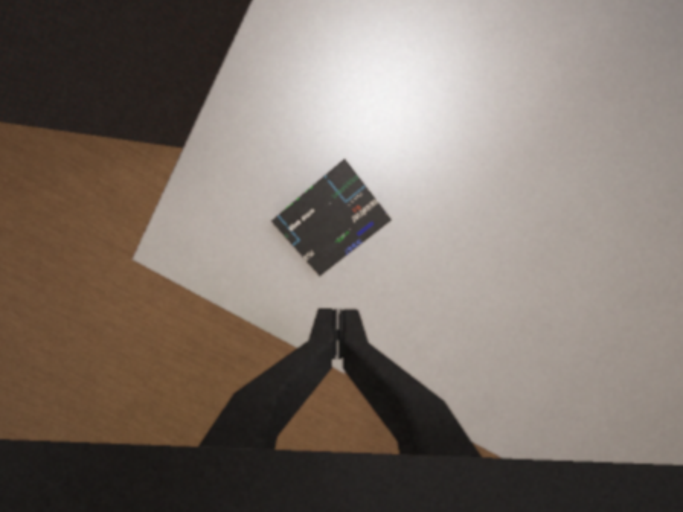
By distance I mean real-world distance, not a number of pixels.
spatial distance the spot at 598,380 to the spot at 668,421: 134mm.
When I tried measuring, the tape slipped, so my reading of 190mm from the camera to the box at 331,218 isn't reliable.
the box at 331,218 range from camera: 315mm.
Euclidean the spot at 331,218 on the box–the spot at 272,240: 80mm.
